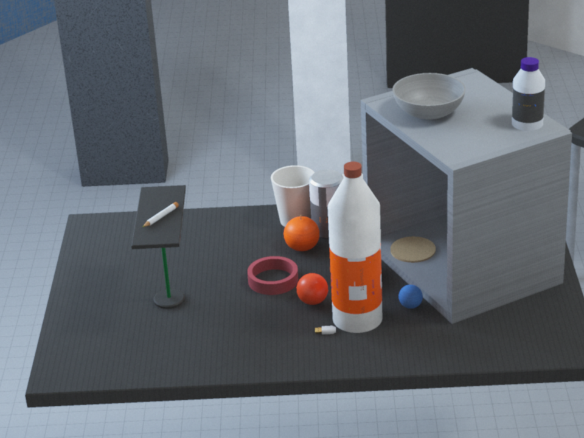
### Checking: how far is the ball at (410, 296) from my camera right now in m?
2.52

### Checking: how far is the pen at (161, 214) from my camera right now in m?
2.49

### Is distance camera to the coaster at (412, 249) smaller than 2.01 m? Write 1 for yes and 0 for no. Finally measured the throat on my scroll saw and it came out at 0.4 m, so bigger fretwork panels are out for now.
0.

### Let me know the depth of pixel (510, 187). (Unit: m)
2.41

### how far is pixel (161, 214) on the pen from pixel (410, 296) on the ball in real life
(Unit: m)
0.46

